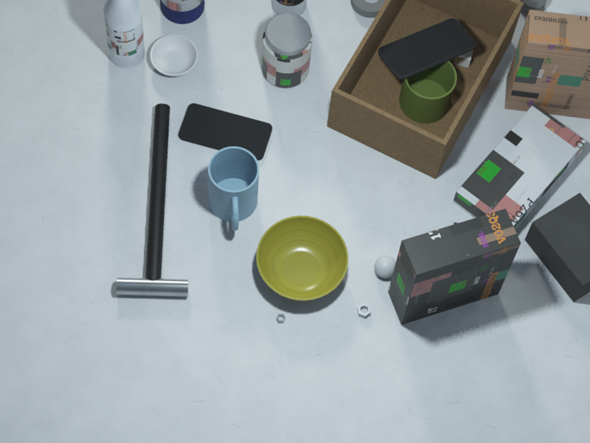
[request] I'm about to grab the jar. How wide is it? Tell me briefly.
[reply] It measures about 0.08 metres.
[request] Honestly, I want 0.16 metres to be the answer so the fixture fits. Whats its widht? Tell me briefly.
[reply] The jar: about 0.08 metres.
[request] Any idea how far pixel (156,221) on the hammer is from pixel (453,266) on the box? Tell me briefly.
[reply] Straight line: 0.49 metres.
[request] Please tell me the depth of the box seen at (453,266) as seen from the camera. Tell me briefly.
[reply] Depth: 2.23 metres.
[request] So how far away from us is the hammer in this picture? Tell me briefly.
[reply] Roughly 2.42 metres from the viewpoint.
